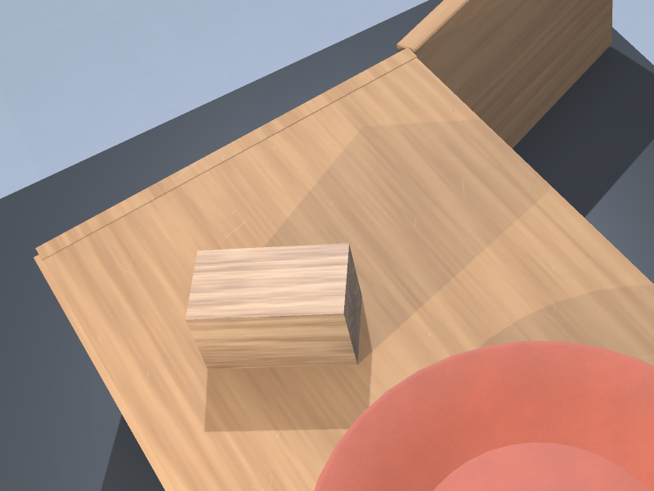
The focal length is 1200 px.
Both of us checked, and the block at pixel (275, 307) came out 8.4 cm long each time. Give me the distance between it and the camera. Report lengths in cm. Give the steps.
Real size = 8.4 cm (as stated)
Edge pixels: (187, 309), (361, 303)
Size in pixels = √((361 − 187)² + (309 − 303)²) = 174 px
Depth = focal length × real size / size in pixels = 1200 × 8.4 / 174 = 57.9 cm
